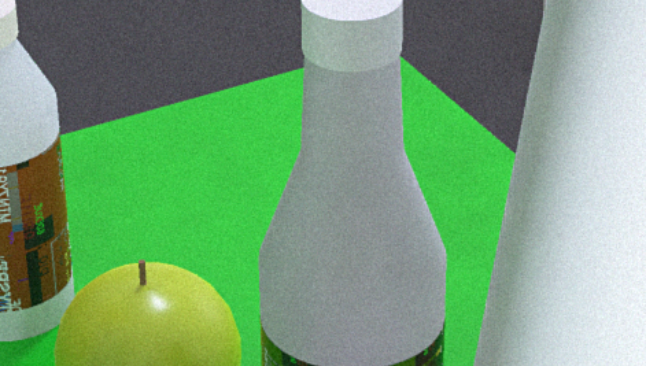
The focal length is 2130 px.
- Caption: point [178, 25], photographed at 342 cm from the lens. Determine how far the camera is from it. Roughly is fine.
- 342 cm.
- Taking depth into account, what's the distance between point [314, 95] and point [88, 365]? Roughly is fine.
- Straight line: 23 cm.
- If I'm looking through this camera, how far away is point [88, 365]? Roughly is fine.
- It's 94 cm away.
